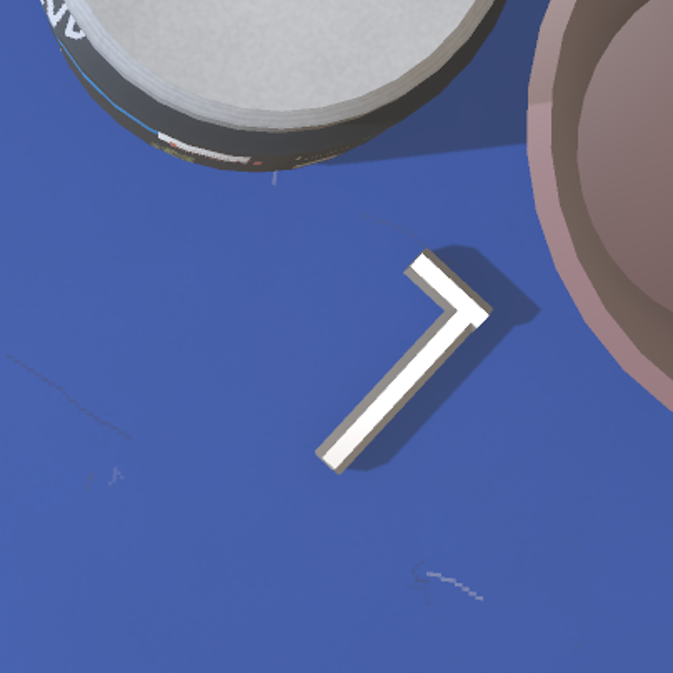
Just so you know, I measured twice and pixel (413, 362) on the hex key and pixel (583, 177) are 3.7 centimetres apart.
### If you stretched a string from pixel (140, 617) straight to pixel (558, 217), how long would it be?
11.2 centimetres.

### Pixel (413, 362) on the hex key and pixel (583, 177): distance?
3.7 centimetres.

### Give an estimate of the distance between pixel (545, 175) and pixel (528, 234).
8.1 centimetres.

